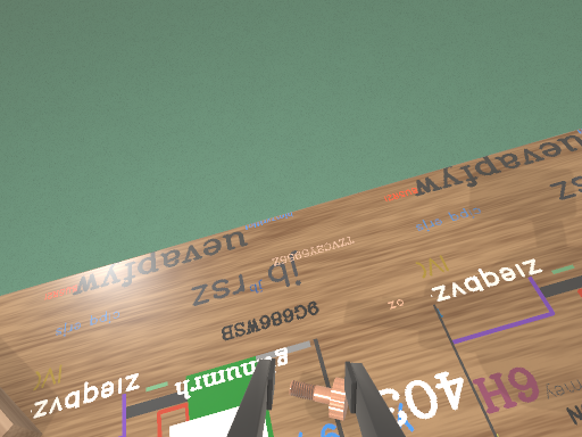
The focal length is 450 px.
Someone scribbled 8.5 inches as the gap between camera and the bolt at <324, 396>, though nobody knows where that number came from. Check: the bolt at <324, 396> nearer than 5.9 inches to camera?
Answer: No
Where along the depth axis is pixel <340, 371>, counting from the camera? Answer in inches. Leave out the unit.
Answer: 9.5
